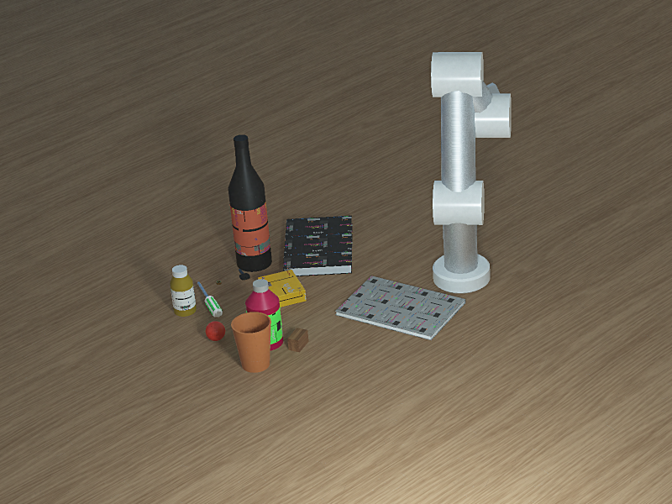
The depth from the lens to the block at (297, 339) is 3.4 m.
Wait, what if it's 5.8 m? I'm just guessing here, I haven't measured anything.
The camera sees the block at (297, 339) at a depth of 3.4 m.
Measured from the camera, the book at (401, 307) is 3.5 m away.
